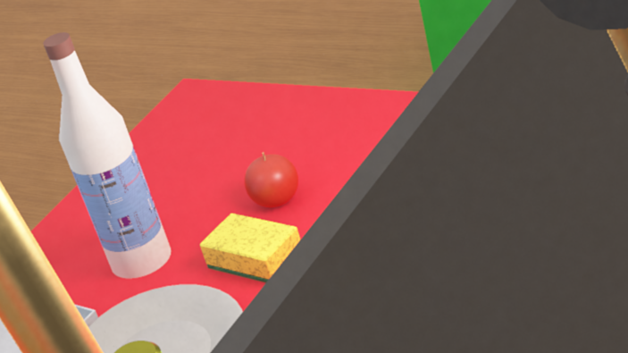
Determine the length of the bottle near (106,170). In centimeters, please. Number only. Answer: 31
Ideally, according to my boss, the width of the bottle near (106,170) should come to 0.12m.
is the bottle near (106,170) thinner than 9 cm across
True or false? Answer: True
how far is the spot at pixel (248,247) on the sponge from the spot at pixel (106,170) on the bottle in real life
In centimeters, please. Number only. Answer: 18
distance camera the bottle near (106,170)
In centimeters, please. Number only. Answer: 148
